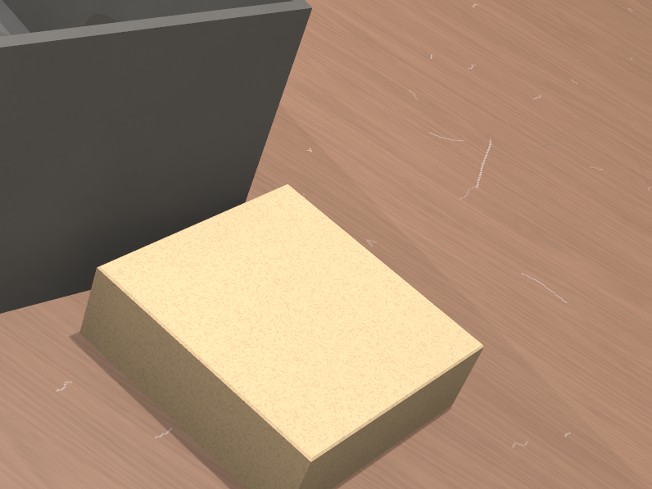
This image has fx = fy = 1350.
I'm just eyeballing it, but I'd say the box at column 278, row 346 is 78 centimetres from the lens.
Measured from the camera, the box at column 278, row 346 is 48.4 centimetres away.
